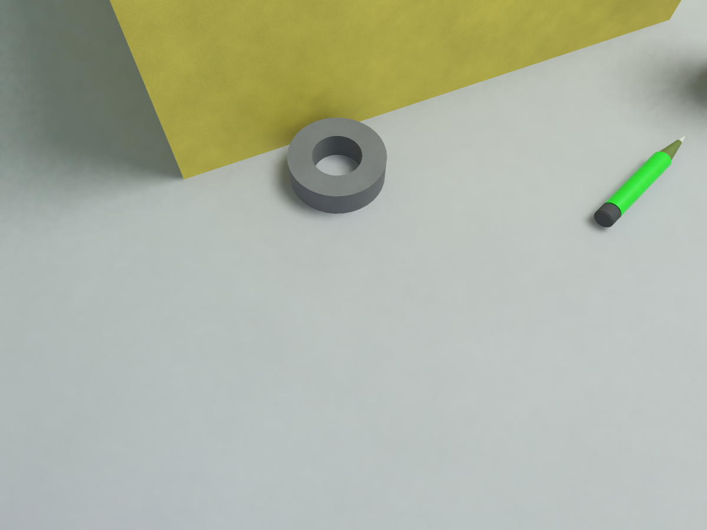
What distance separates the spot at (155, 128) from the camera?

About 386 mm.

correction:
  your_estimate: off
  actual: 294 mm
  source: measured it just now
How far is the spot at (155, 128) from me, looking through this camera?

According to the information above, 294 mm.

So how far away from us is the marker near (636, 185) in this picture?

Depth: 269 mm.

